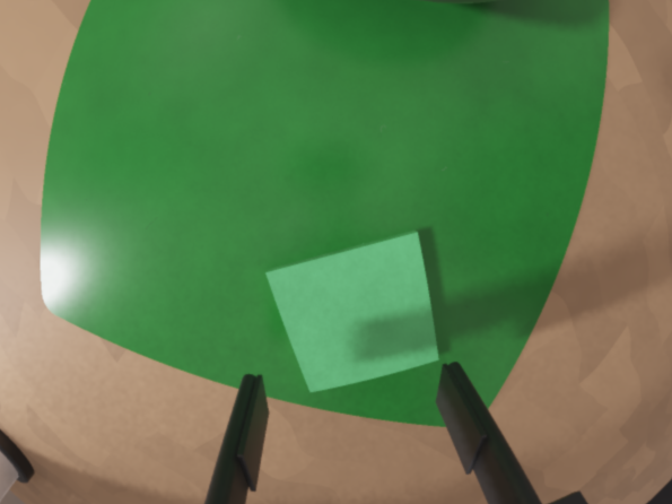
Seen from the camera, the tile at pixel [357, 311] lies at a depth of 15 cm.
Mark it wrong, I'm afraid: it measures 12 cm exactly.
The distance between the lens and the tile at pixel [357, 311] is 12 cm.
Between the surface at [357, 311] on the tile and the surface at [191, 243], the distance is 7 cm.
